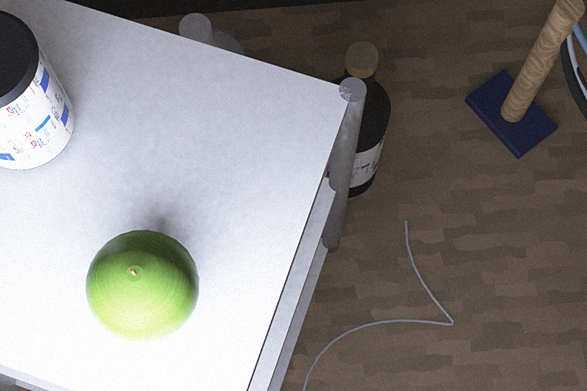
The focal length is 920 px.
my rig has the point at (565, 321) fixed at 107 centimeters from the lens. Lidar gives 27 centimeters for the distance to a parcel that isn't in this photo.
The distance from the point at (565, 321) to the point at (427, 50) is 38 centimeters.
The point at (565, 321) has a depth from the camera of 107 centimeters.
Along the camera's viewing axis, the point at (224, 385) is 62 centimeters out.
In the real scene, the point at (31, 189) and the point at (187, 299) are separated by 16 centimeters, point to point.
